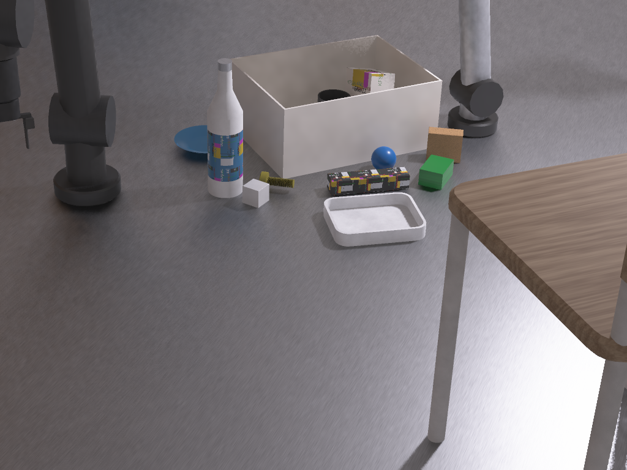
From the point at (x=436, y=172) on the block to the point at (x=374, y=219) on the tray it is 0.2 m.
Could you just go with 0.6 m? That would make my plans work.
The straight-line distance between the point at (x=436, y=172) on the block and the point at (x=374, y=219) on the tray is 0.2 m.
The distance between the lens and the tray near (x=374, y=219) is 2.5 m.
